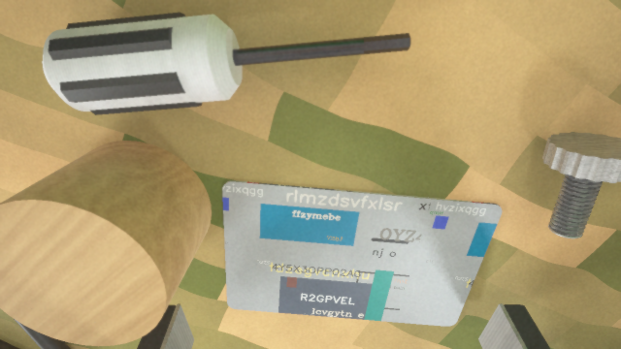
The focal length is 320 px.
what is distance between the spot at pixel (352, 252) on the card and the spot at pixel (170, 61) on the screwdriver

0.077 m

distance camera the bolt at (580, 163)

0.074 m

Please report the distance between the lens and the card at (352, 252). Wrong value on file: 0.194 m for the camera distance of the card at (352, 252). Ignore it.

0.106 m

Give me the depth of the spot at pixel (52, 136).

0.092 m

